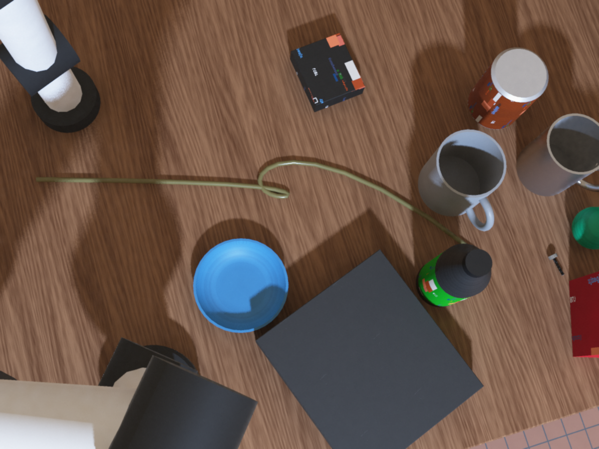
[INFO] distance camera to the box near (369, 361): 90.1 centimeters.
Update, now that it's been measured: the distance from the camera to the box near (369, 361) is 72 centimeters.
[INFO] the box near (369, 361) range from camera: 72 centimeters.
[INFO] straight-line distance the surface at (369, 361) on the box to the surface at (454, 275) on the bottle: 12.6 centimeters.
